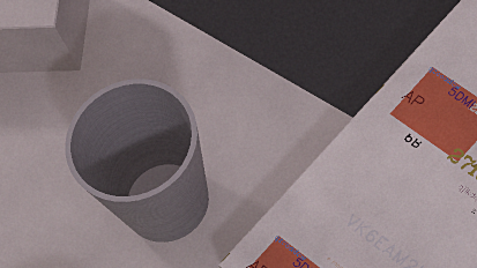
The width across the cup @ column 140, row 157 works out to 6.8 centimeters.
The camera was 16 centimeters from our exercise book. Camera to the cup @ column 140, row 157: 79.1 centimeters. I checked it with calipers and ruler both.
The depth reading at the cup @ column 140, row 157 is 79.1 centimeters.
